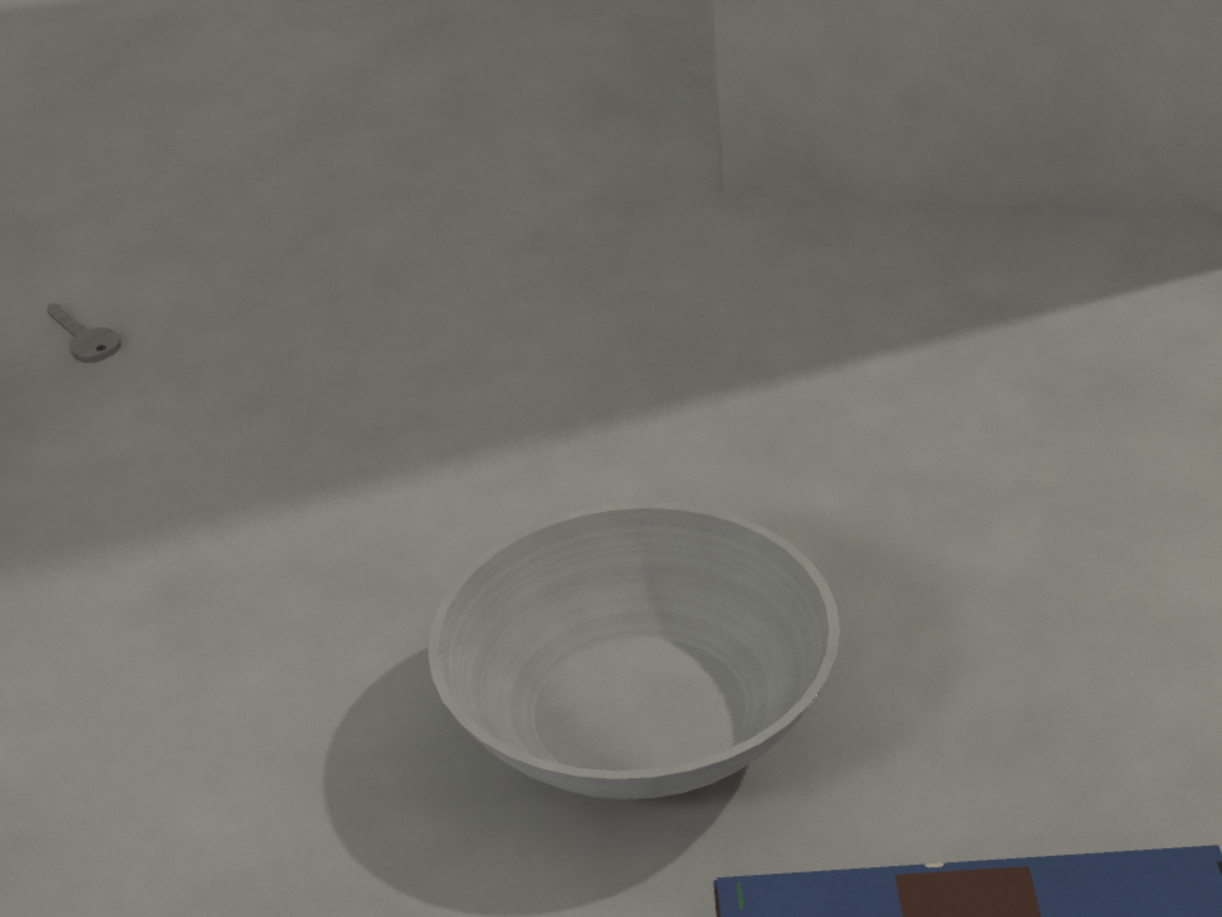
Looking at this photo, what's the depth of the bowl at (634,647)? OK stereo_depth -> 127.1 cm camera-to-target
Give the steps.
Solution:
Depth = 127.1 cm (from the question)
There's nothing to calculate: the depth is 127.1 cm.
